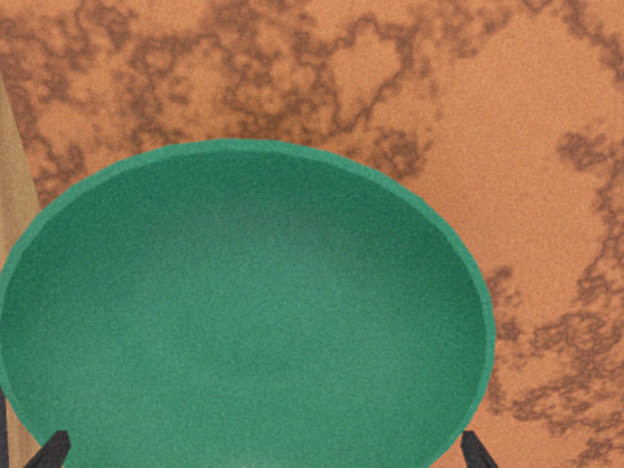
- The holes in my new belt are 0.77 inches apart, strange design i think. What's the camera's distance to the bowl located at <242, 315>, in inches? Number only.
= 7.8
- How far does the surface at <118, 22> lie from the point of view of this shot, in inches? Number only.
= 5.9
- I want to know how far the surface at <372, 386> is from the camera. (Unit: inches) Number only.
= 8.1
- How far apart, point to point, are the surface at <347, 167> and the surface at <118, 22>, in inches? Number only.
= 3.2
